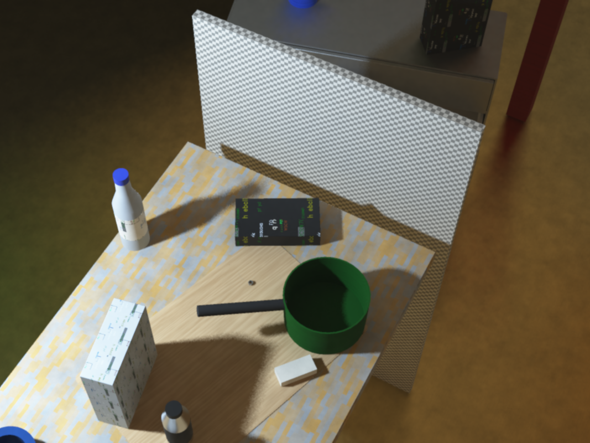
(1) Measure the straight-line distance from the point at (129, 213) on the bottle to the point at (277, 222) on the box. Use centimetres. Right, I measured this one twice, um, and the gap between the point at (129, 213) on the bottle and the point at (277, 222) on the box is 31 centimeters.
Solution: 31 centimeters.
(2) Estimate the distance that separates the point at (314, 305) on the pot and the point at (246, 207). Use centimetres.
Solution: About 26 centimeters.
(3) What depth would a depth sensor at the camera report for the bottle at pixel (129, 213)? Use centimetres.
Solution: About 188 centimeters.
